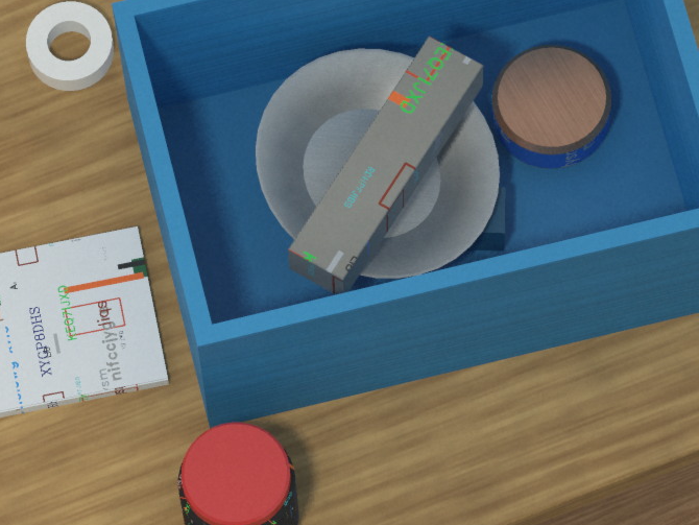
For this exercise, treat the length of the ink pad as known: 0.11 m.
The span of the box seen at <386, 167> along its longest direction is 0.19 m.
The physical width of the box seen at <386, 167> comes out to 0.05 m.
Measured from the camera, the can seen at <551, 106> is 3.17 m away.
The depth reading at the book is 3.16 m.
